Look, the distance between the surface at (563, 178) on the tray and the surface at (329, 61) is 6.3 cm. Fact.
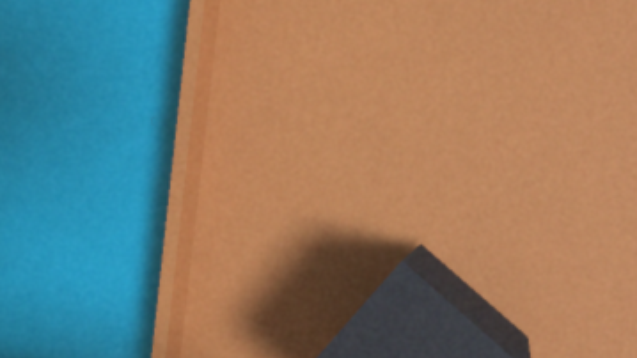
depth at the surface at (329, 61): 18 cm
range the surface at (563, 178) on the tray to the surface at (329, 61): 6.3 cm
